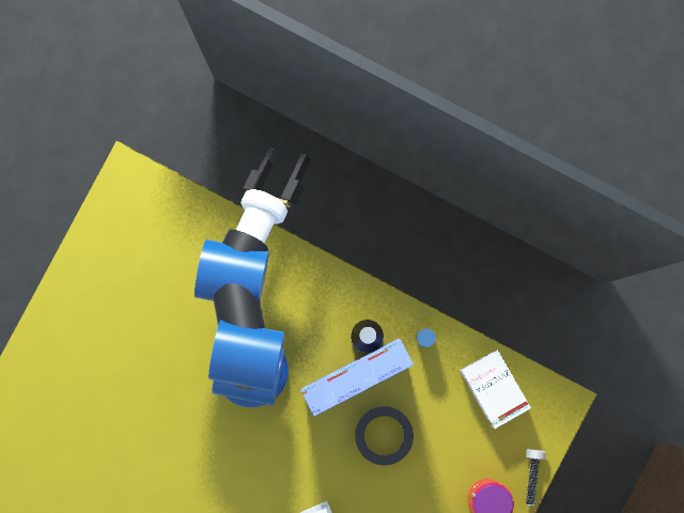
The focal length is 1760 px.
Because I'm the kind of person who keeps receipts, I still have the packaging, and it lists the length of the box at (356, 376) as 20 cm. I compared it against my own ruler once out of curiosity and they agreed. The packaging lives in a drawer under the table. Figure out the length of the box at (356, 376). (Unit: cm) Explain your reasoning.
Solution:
Actual size ≈ 20.0 cm (your figure)
So the length is 20.0 cm.
